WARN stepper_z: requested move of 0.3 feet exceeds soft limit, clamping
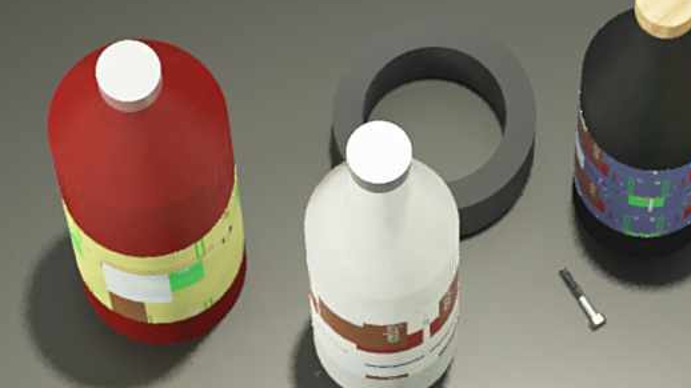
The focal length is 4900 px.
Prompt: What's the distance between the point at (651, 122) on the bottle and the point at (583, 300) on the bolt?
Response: approximately 0.7 feet

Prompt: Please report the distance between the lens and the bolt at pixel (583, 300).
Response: approximately 8.5 feet

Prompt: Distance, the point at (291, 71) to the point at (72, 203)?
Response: approximately 0.8 feet

